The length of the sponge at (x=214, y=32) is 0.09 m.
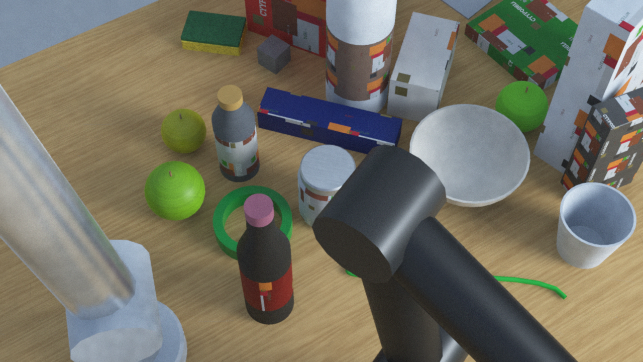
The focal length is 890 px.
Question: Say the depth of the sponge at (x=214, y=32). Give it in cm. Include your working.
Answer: Actual span ≈ 9.0 cm (from the question)
Edge pixels: (183, 29), (244, 36)
Span in pixels = √((244 − 183)² + (36 − 29)²) = 61 px
Depth = focal length × actual span ÷ span in pixels = 890 × 9.0 ÷ 61 = 131.3 cm
